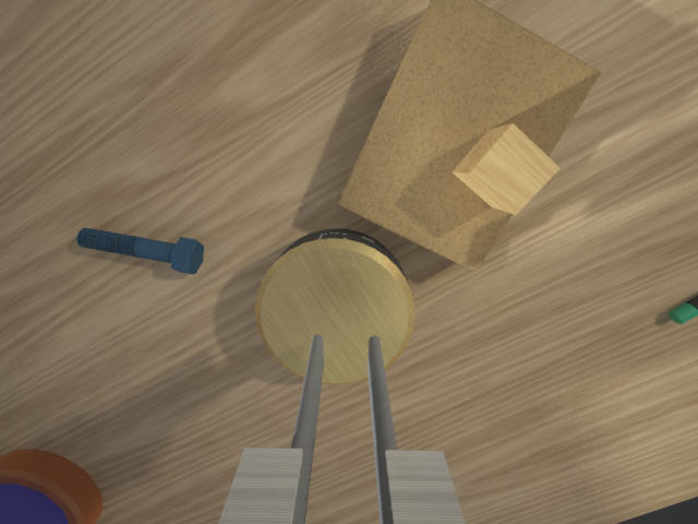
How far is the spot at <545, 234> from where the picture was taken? 18.8 cm
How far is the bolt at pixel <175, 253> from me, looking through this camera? 17.8 cm
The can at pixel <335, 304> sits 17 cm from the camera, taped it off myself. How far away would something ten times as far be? 170 cm
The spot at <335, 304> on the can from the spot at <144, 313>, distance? 13.7 cm
